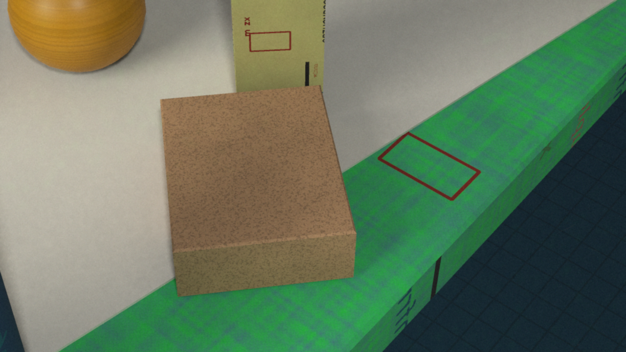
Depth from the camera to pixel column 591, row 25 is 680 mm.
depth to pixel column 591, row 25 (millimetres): 680
